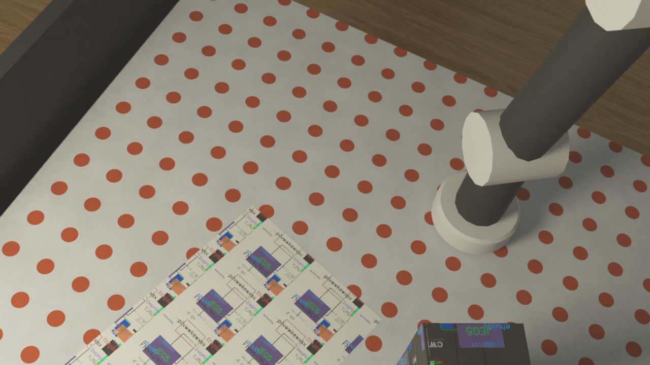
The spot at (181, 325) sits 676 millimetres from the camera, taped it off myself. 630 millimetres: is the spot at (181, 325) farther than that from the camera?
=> Yes.
